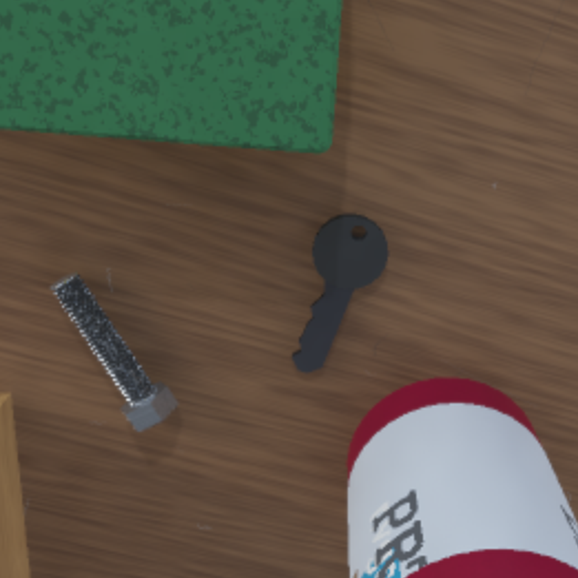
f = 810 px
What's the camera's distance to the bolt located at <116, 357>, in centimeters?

21

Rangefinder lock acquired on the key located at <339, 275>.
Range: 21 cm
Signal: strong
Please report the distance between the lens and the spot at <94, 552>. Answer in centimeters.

25

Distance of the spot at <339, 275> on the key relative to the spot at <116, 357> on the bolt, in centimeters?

6

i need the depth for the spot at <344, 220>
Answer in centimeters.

20

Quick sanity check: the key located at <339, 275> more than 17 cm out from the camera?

Yes

